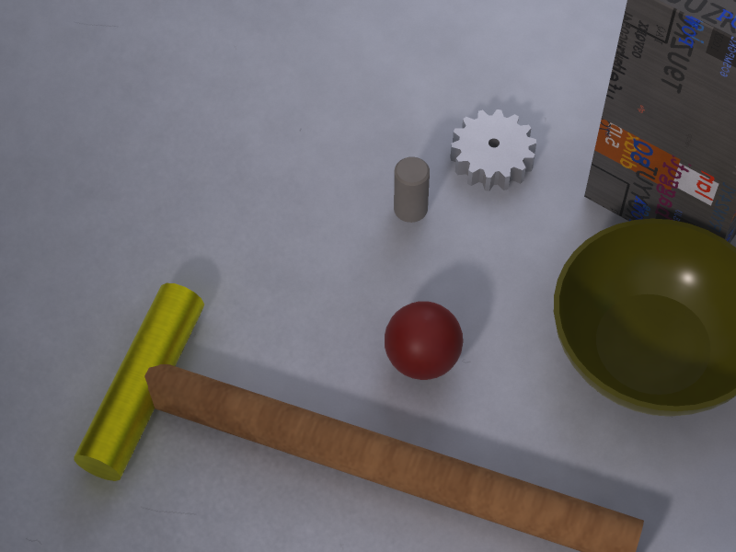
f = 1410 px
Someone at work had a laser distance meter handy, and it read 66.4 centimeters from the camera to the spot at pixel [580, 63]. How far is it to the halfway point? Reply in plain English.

That comes to 33.2 centimeters.

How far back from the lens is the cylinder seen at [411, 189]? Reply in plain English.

Depth: 59.5 centimeters.

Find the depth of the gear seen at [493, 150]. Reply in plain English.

That's 62.5 centimeters.

